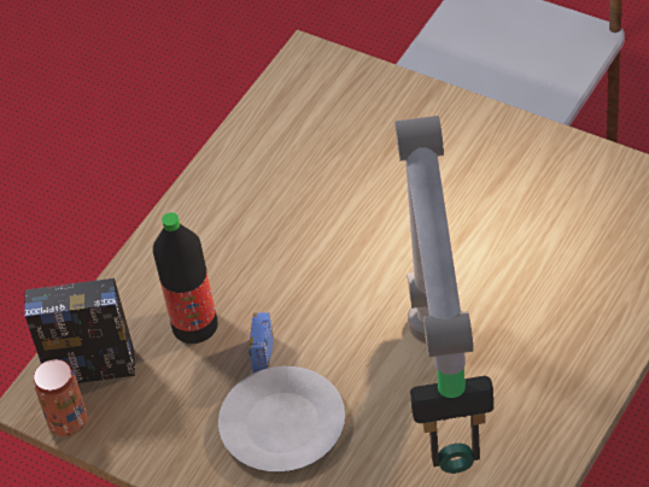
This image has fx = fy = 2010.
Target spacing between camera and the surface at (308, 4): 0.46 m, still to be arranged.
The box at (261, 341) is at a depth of 3.65 m.
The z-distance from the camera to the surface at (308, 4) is 5.5 m.
